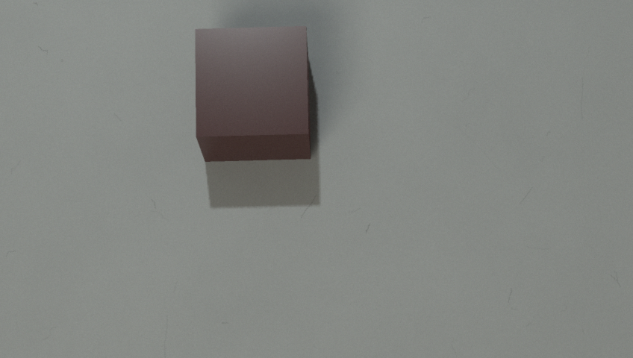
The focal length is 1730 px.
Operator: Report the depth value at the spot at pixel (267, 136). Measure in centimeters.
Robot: around 54.8 cm
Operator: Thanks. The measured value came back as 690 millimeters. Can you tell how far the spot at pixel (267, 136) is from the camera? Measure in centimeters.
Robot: 69 cm
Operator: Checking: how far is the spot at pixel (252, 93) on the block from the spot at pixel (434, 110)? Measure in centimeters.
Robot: around 8.7 cm
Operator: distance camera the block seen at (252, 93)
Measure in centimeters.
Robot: around 69.1 cm
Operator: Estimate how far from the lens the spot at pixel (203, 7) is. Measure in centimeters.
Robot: around 74.5 cm
